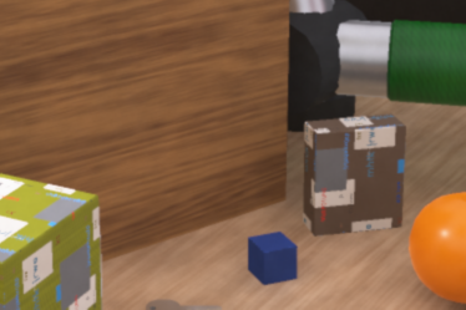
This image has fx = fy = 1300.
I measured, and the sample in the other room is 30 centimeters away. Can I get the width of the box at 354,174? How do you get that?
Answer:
Distance from the camera ≈ 102.7 cm
Edge pixels: (304, 174), (403, 174)
Size in the image = 403 - 304 = 99 px
True size = distance from the camera · size in the image / focal length = 102.7 · 99 / 1300 = 7.8 cm
